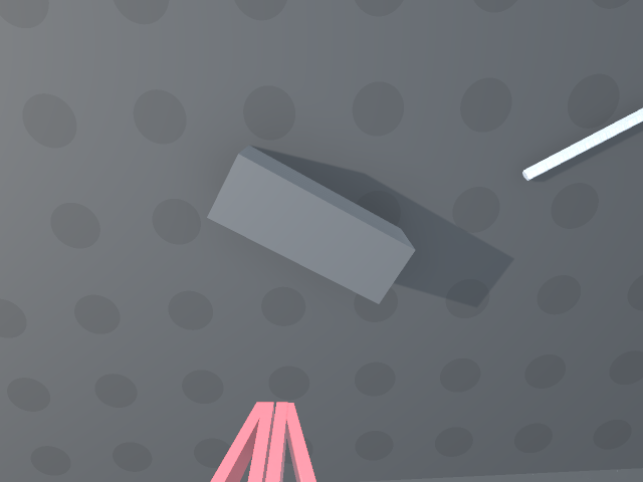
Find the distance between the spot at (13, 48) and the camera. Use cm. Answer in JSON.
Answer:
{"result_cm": 20.8}
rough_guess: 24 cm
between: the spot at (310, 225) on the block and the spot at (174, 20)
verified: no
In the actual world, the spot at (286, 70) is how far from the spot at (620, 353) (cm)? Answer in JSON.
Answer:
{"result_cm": 28.5}
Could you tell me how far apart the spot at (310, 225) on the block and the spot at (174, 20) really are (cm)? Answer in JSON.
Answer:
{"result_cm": 12.4}
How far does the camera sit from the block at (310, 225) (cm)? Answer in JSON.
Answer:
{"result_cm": 20.6}
